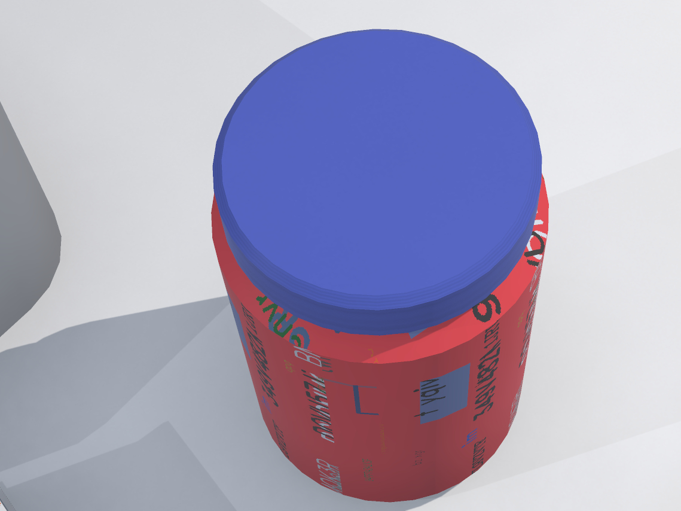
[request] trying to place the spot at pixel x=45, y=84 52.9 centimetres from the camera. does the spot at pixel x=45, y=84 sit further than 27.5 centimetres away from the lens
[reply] Yes
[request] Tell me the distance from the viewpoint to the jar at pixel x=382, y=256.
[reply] Roughly 24.9 centimetres.
